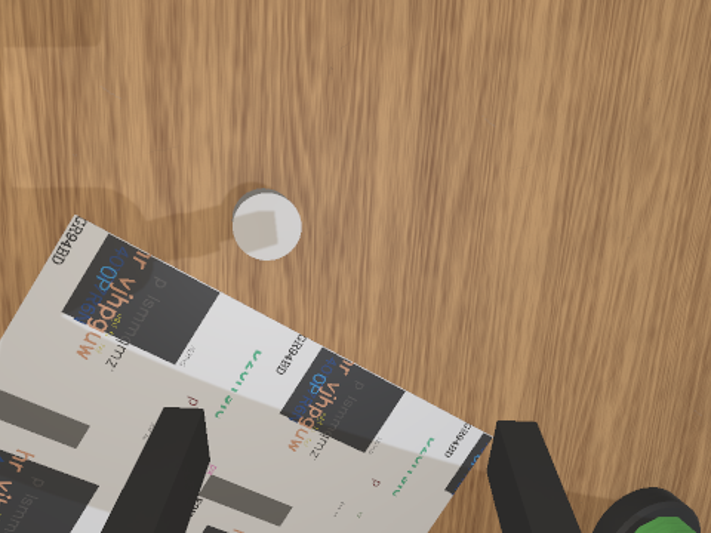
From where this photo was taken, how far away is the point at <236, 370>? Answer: Depth: 0.305 m.
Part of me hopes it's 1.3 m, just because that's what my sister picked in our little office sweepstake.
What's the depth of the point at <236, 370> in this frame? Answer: Looks like 0.305 m.
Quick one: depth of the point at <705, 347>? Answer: It's about 0.388 m away.
